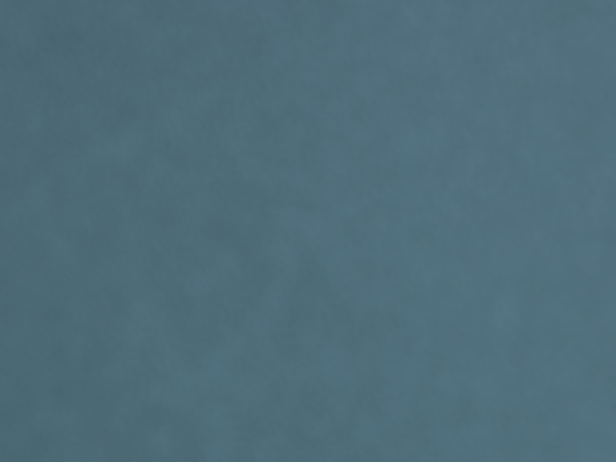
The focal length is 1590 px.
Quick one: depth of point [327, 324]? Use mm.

Roughly 136 millimeters.

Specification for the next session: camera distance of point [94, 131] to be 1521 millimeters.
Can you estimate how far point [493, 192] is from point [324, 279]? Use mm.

Roughly 22 millimeters.

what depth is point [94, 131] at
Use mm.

Roughly 146 millimeters.

